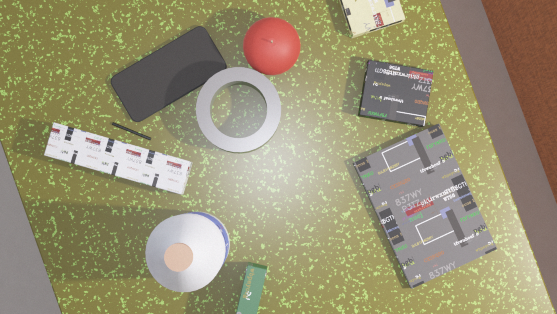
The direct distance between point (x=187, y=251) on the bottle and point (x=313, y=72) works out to 41.3 cm.
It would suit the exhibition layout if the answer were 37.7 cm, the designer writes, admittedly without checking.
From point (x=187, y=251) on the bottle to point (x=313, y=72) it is 41.3 cm.
